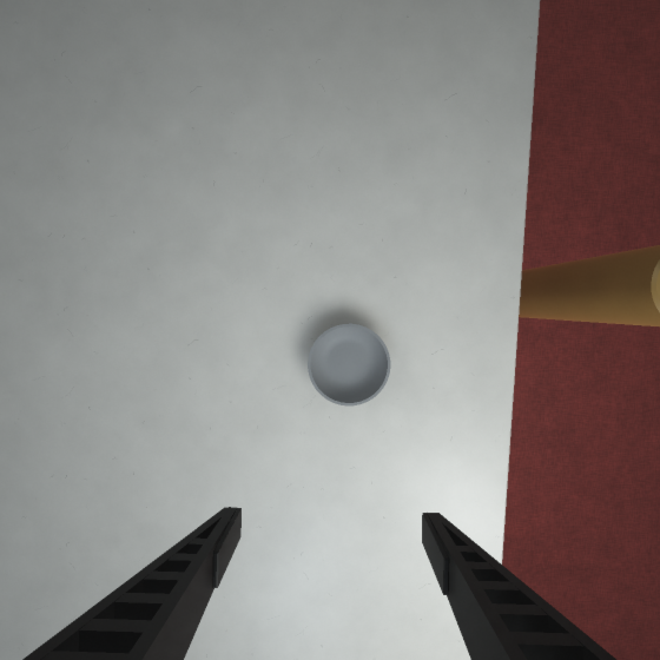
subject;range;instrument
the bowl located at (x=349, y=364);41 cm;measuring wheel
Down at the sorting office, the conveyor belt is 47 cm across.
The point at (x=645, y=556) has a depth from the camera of 127 cm.
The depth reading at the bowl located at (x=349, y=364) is 41 cm.
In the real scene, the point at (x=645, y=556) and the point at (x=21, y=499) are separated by 171 cm, point to point.
